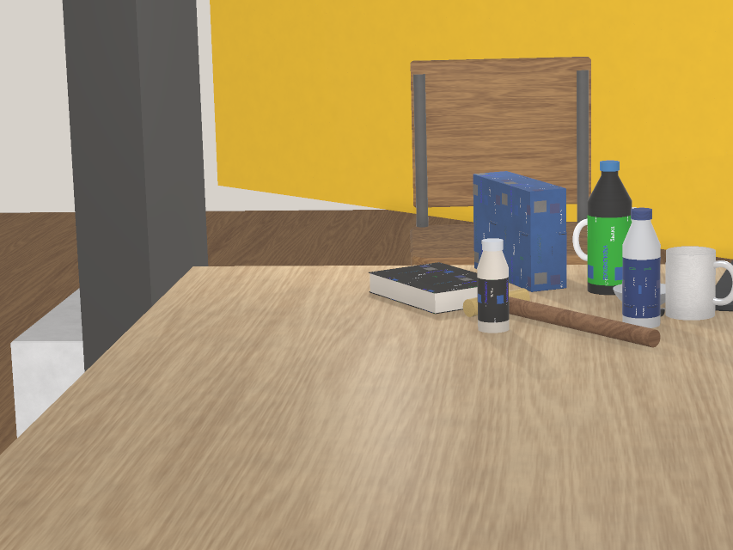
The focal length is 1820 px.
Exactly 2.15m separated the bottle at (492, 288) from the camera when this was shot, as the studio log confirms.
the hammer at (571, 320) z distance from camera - 2.15m
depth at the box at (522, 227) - 2.38m
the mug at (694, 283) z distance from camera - 2.19m
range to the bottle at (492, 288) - 2.15m
